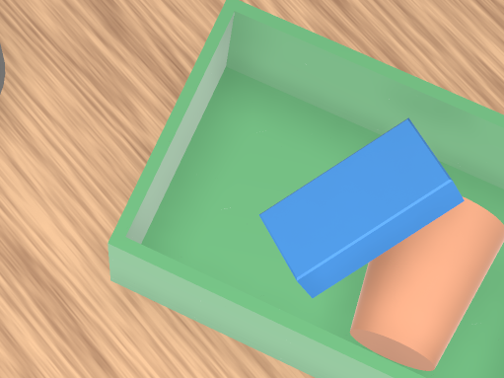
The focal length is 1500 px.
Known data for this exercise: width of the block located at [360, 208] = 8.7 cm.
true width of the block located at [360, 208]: 8.7 cm
